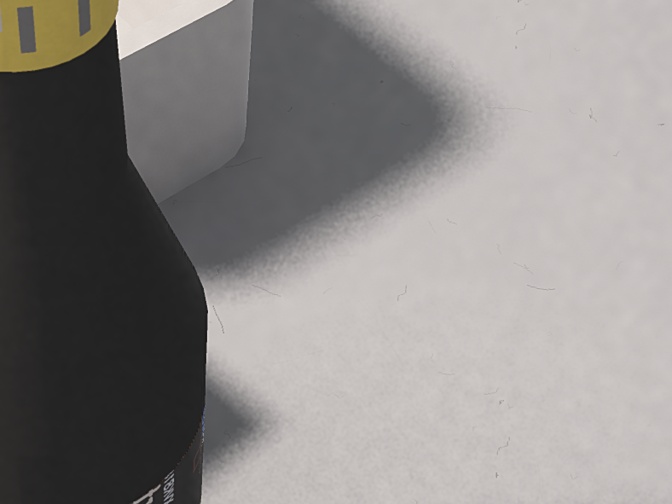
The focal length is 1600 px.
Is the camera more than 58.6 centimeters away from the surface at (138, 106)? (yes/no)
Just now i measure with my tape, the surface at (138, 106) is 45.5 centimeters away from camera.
No.

